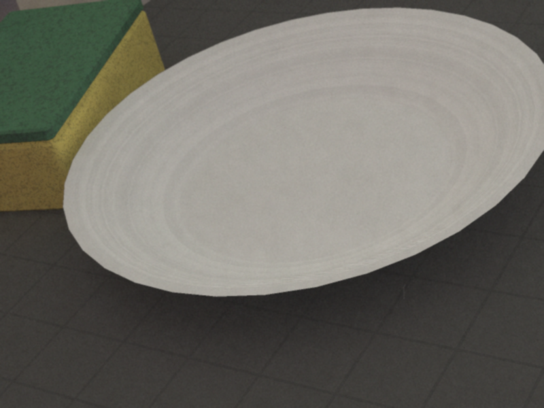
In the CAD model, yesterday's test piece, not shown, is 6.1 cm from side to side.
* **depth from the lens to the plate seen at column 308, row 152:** 45.1 cm
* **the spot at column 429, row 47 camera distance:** 46.9 cm
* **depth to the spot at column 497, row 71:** 43.8 cm
